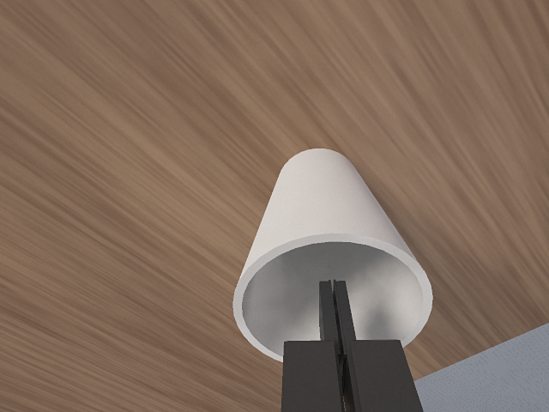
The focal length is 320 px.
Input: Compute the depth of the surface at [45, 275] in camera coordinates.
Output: 24 centimeters
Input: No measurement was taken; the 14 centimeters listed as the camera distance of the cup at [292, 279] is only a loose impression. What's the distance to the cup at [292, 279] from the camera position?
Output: 15 centimeters
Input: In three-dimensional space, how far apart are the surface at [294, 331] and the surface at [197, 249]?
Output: 10 centimeters
